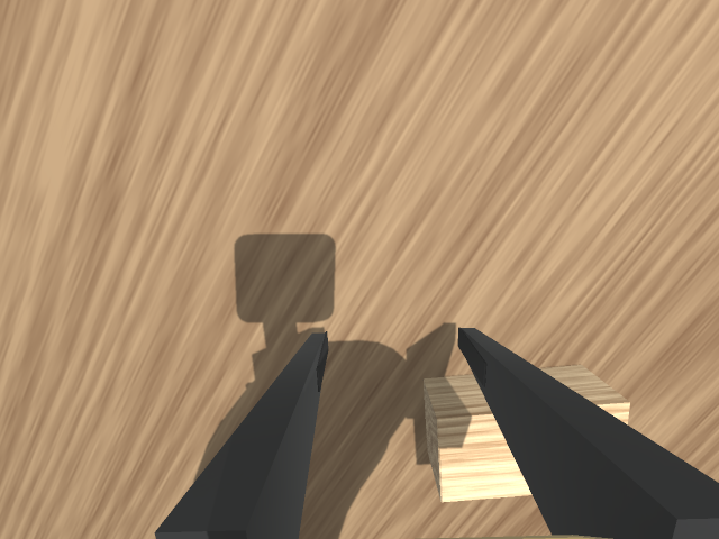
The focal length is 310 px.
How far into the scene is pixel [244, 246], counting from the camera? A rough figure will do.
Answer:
The camera is separated from pixel [244, 246] by 14 cm.
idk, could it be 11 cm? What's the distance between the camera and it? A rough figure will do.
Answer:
The scene depth at pixel [244, 246] is 14 cm.
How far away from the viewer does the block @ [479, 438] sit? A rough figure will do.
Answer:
The distance from the camera to the block @ [479, 438] is 13 cm.
